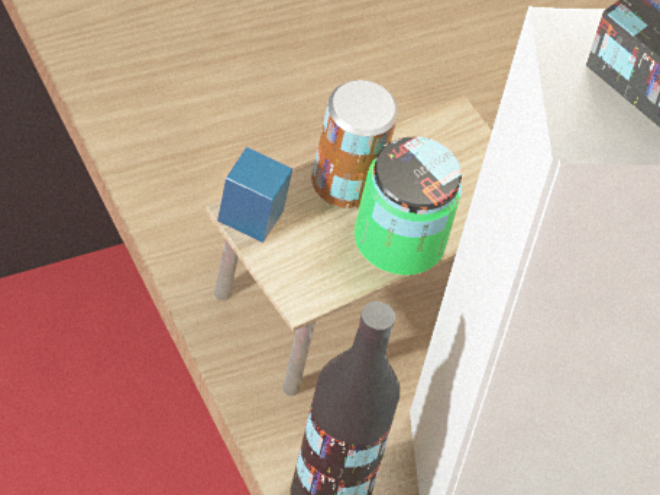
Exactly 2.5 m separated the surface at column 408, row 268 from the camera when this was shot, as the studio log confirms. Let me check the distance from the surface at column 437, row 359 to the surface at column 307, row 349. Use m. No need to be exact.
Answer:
0.1
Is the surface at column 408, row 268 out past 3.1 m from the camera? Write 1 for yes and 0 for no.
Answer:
0
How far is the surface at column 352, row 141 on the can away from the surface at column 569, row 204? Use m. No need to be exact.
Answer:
0.3
